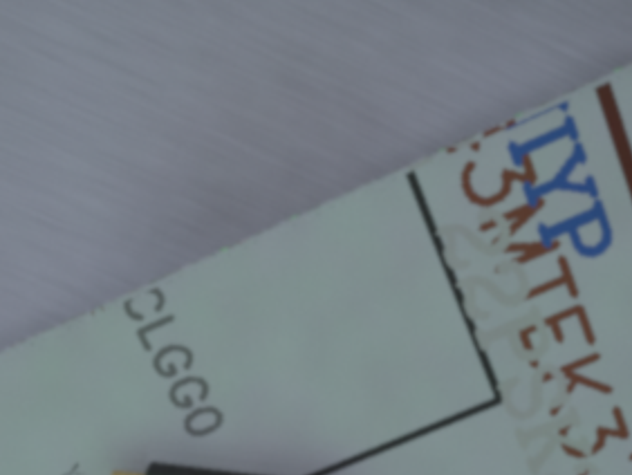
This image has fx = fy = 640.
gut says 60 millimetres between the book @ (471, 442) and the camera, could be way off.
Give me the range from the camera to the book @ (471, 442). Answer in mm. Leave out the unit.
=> 126
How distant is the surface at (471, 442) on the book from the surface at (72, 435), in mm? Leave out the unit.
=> 81
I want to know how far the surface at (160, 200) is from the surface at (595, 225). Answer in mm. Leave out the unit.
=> 86
